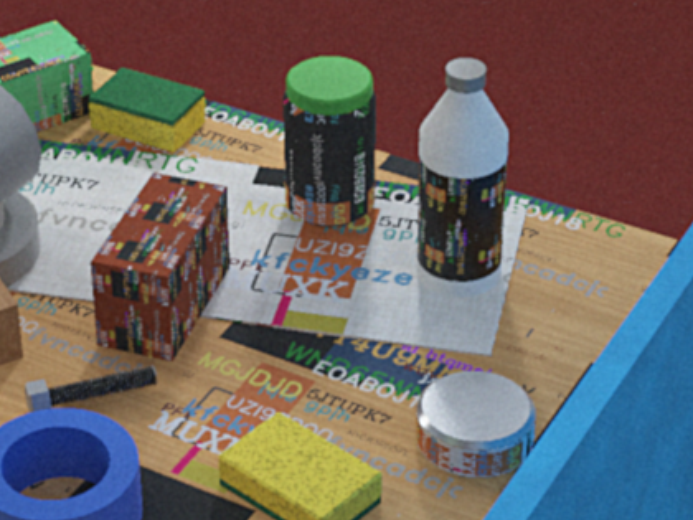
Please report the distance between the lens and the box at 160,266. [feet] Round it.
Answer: 5 ft
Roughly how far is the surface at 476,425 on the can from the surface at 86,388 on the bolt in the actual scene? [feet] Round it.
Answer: 1 ft
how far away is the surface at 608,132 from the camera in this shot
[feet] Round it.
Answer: 11 ft
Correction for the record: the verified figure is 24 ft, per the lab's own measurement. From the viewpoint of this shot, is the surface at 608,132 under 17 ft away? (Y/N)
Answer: N
